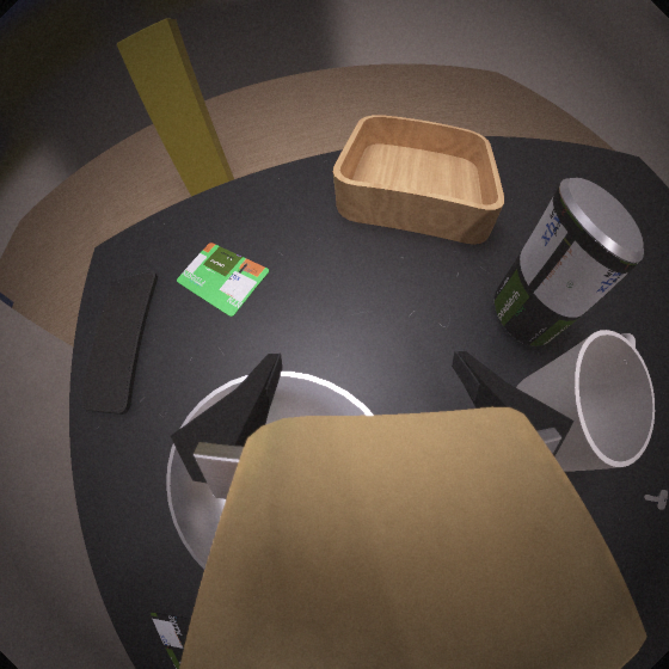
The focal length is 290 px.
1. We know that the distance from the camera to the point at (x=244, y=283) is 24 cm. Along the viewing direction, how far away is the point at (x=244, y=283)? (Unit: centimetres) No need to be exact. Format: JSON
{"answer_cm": 24}
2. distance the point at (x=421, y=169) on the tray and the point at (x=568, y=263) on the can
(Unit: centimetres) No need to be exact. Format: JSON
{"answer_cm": 23}
